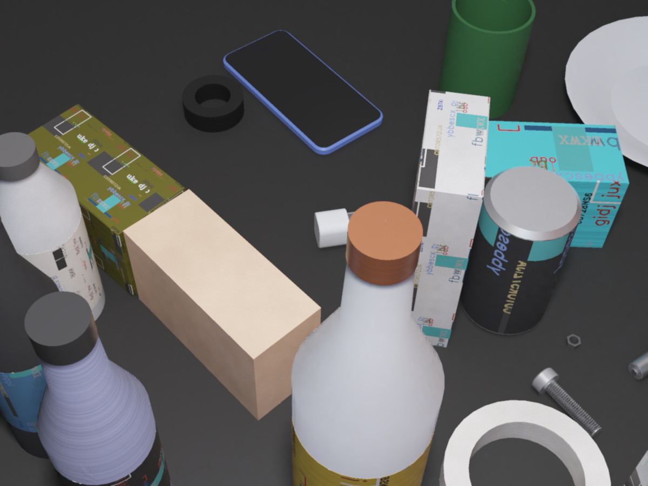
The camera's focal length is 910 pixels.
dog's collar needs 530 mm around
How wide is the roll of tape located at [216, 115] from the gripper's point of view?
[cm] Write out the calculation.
Distance ≈ 81.2 cm
Endpoints: (183, 106), (243, 101)
Span in pixels = √((243 − 183)² + (106 − 101)²) = 60 px
Physical span = distance × span in pixels / focal length = 81.2 × 60 / 910 = 5.4 cm
